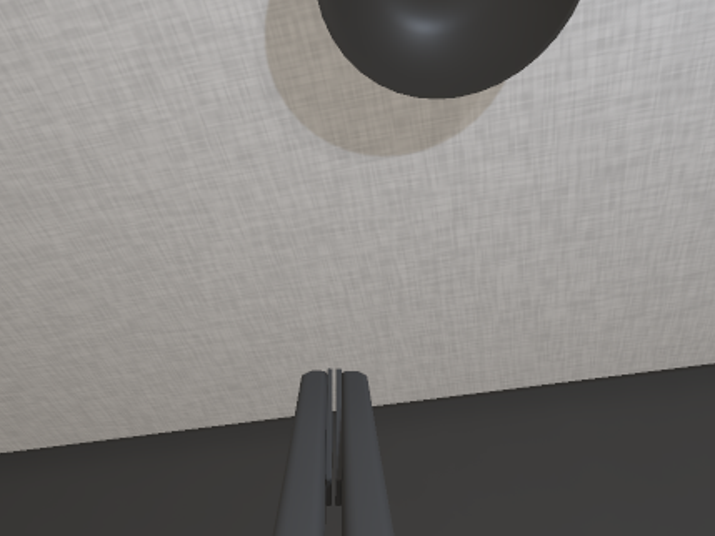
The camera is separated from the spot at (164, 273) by 562 mm.
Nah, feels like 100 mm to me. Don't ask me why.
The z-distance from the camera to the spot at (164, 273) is 562 mm.
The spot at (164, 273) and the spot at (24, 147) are 165 mm apart.
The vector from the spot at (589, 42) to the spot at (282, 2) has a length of 221 mm.
